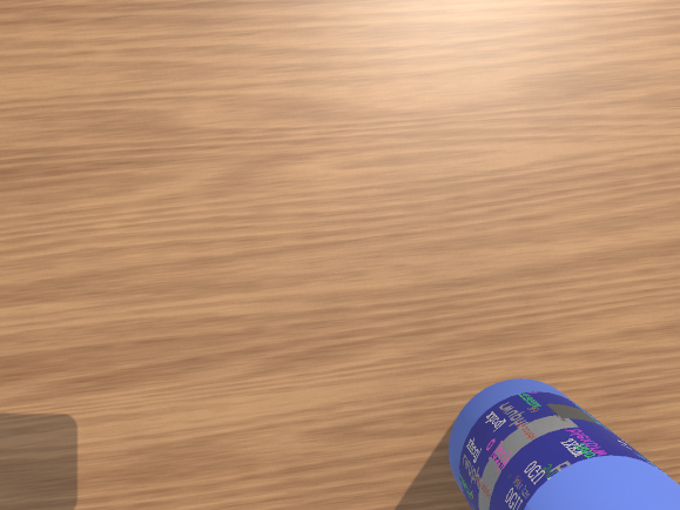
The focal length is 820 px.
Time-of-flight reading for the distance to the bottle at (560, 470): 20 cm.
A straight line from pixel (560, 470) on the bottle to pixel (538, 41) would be 14 cm long.
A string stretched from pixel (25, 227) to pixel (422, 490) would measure 15 cm.
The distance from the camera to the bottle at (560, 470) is 20 cm.
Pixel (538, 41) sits 26 cm from the camera.
